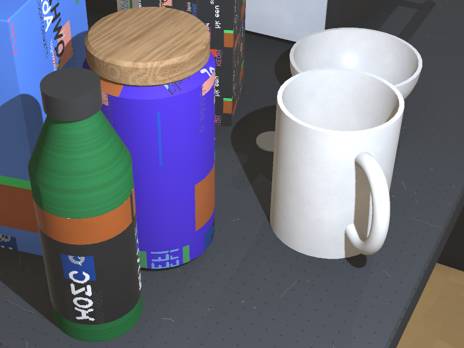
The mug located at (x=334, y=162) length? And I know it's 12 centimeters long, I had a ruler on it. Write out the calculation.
True span = 12.0 cm (from the question)
There's nothing to calculate: the length is 12.0 cm.
